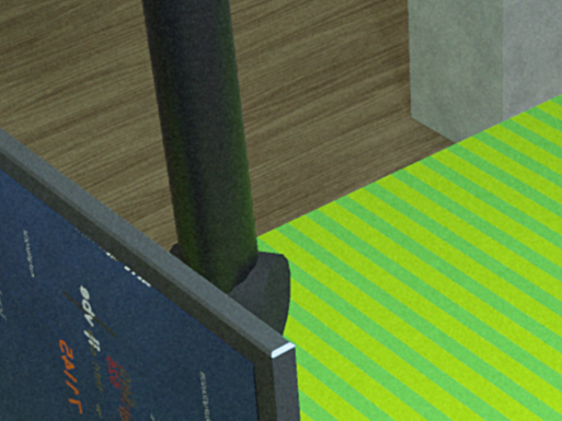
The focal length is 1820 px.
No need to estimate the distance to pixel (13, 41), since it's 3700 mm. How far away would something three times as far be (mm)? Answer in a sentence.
Going by the figure you gave, it's 11100 mm.
